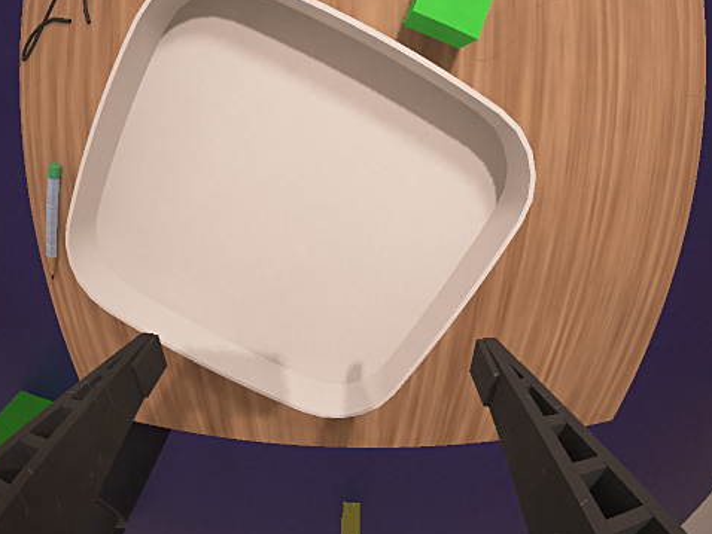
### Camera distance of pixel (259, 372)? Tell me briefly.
Close to 24.2 centimetres.

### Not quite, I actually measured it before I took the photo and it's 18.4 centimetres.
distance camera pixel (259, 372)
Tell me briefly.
You said it's 18.4 centimetres.

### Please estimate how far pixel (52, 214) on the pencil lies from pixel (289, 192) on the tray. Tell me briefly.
I get 13.3 centimetres.

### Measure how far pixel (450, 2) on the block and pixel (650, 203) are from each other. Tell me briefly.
I get 15.4 centimetres.

